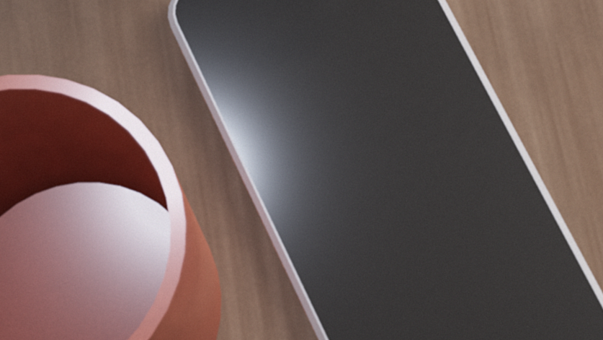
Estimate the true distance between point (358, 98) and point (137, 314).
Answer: 7.8 cm.
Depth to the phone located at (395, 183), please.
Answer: 34 cm.
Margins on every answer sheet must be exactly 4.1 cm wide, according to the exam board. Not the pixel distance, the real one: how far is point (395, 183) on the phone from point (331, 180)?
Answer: 1.6 cm.
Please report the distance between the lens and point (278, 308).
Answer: 34 cm.
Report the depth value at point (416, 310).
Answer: 33.1 cm.
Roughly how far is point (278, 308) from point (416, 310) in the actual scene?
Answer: 3.6 cm.
